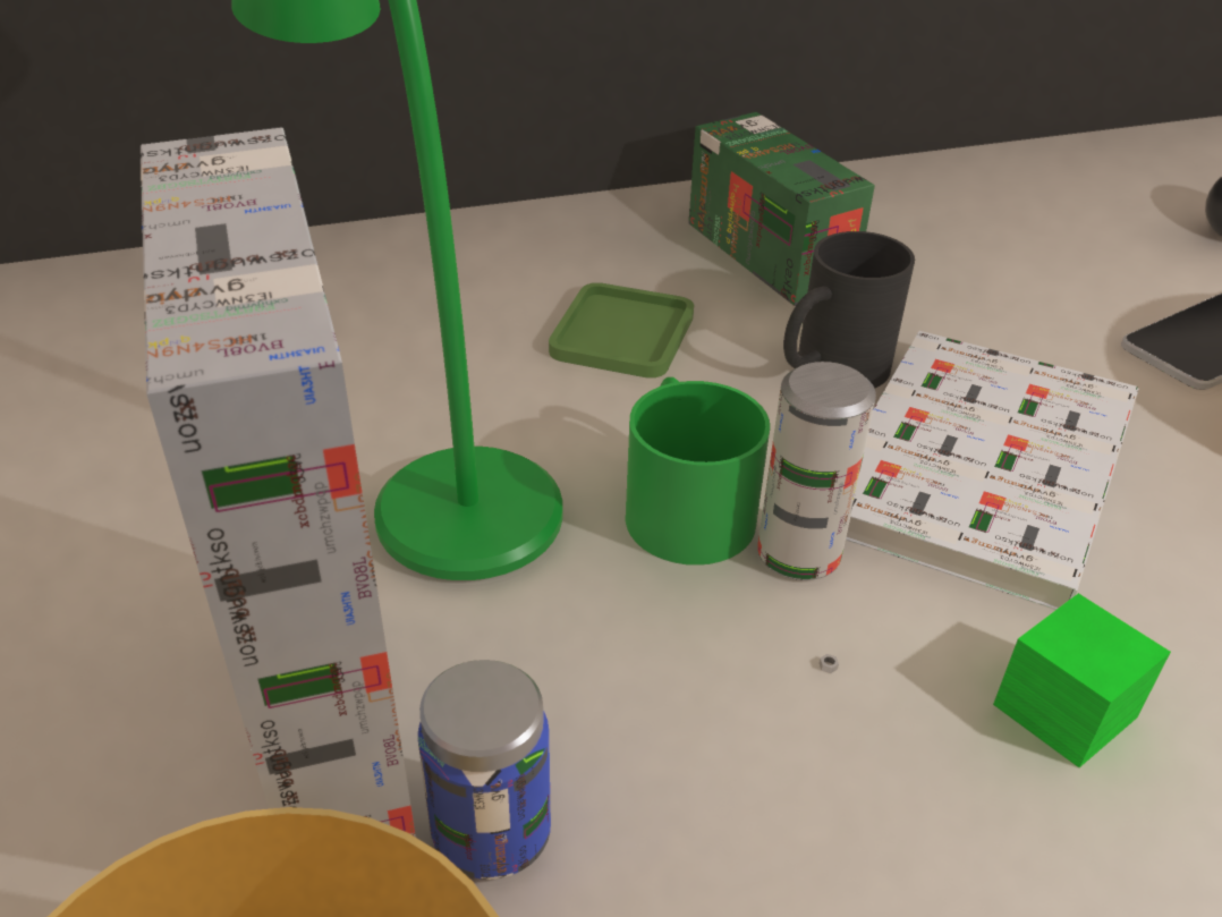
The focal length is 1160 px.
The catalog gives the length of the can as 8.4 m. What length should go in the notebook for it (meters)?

I think there's been a mix-up: it looks like 0.137 m, not 8.4 m.

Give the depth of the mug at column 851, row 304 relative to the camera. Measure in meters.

0.832 m

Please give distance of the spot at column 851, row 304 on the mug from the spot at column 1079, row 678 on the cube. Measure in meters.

0.336 m

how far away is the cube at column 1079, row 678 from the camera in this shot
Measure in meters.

0.597 m

